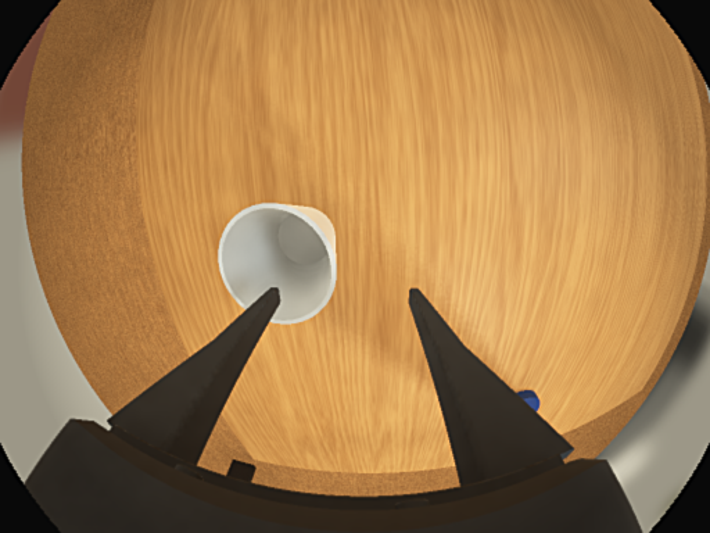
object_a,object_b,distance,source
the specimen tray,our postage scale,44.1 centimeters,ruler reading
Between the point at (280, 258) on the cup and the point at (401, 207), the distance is 11.8 centimeters.
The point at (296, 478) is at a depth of 180.5 centimeters.
